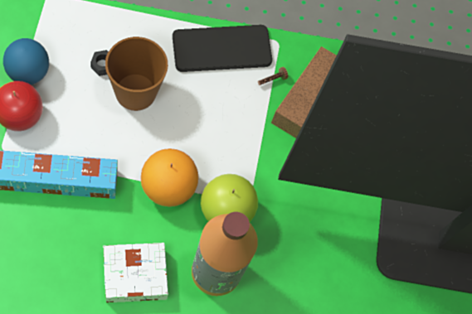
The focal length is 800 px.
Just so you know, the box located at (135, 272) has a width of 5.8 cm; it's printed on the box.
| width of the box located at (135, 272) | 5.8 cm |
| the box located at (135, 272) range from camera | 76.6 cm |
